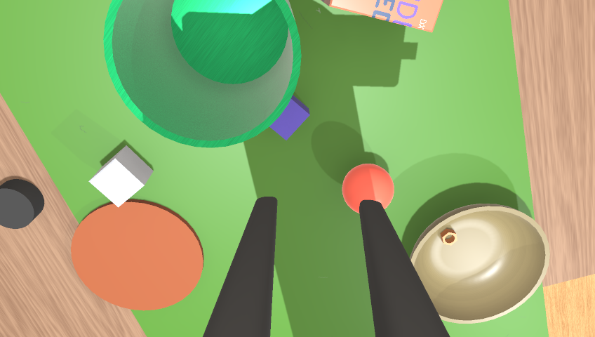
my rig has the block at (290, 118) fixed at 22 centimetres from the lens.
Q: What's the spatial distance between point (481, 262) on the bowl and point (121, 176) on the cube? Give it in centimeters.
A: 21 centimetres
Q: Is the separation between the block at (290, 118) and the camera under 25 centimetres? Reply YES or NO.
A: YES
